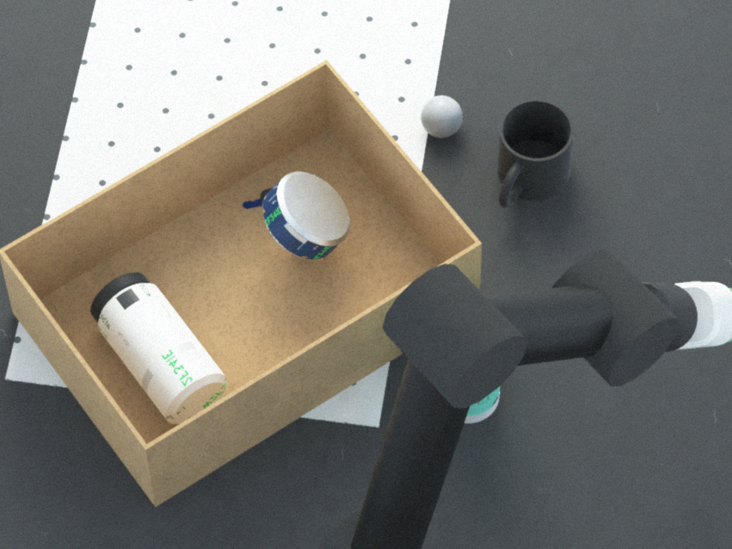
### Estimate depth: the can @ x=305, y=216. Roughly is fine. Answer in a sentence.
I'd say 2.8 metres.

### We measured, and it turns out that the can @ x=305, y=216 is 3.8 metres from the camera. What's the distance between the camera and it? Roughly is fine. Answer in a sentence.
No need to estimate: it's 3.8 metres.

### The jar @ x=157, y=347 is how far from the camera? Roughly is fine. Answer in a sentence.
The camera is 3.7 metres from the jar @ x=157, y=347.

